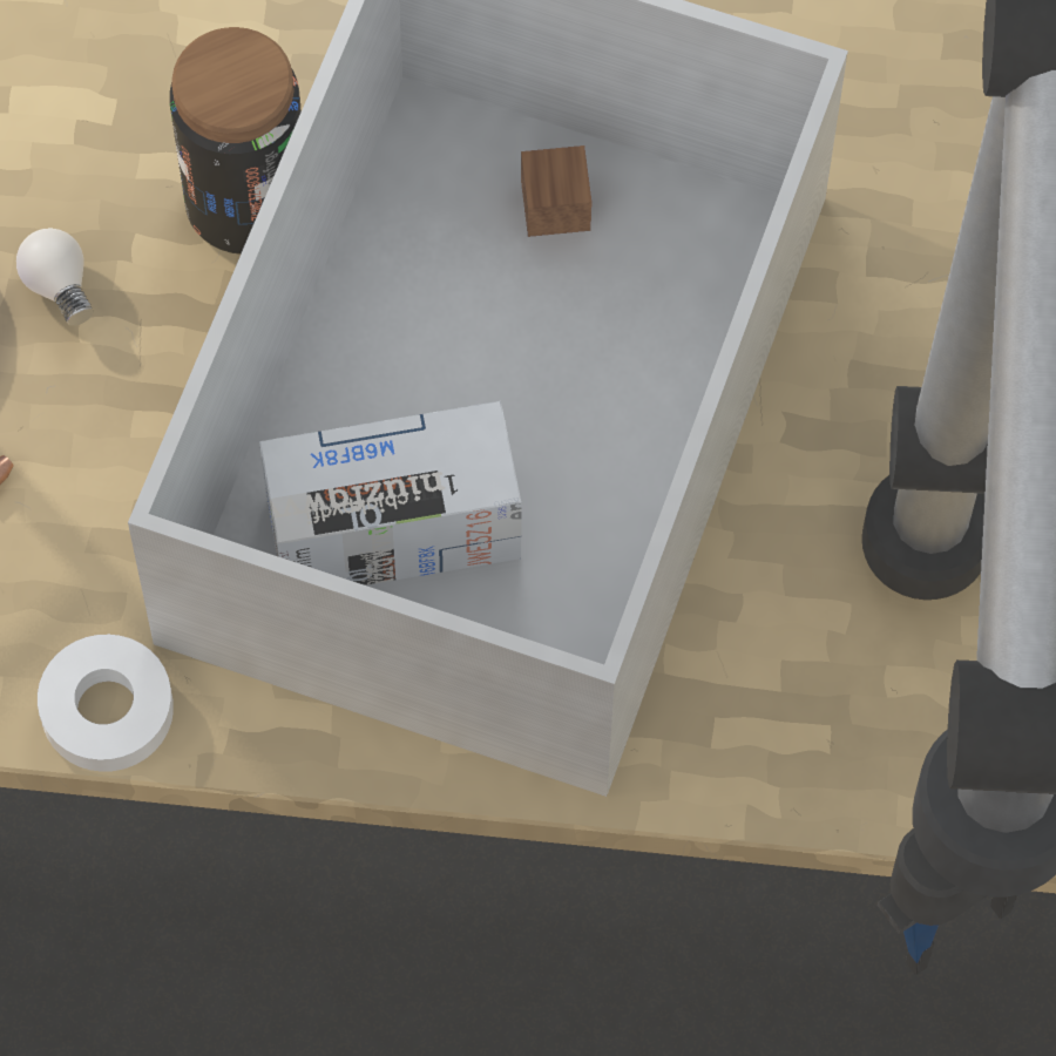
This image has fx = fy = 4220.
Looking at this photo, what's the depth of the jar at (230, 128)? around 2.25 m
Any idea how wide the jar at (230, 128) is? around 0.06 m
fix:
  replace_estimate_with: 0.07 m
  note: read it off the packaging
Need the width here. 0.07 m
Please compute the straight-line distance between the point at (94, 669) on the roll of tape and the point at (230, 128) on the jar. around 0.32 m
